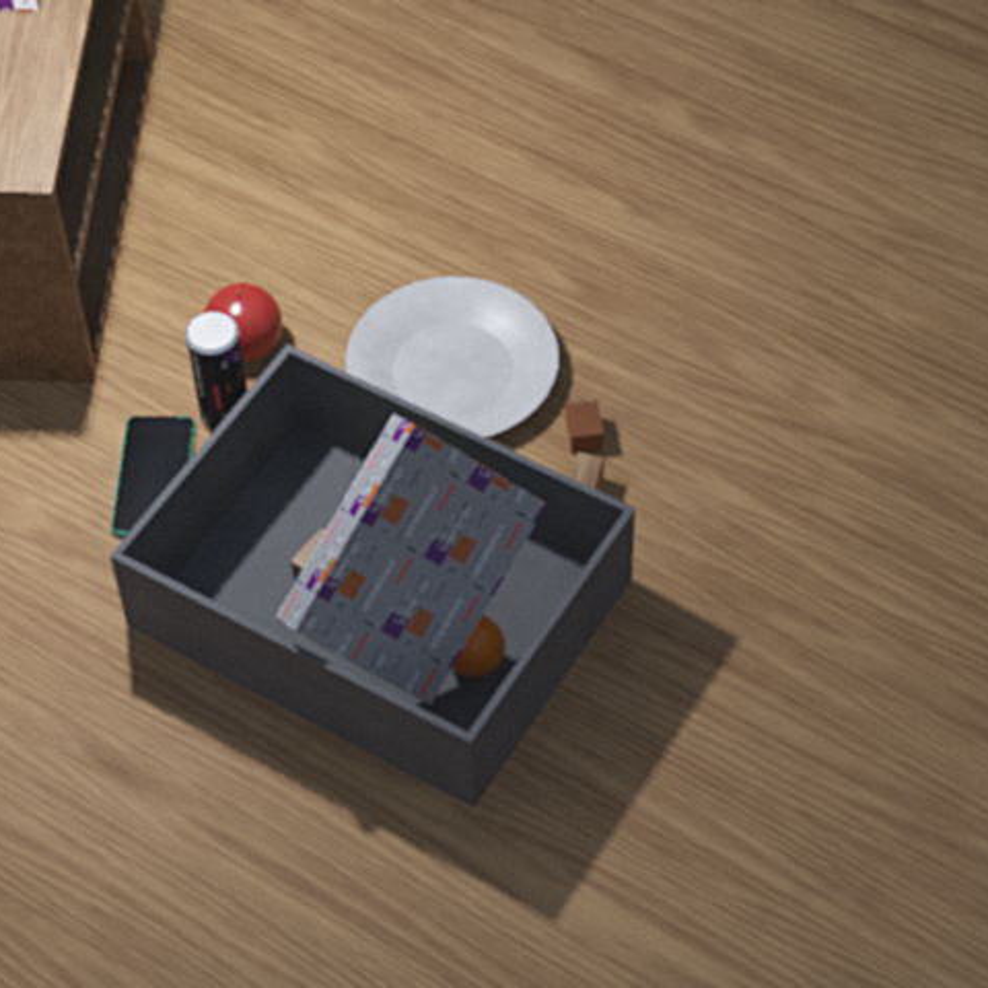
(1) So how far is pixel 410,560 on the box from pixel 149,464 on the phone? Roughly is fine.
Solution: My estimate is 39 centimeters.
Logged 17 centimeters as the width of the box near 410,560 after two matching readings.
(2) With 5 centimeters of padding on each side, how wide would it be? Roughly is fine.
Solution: That would be 27 centimeters.
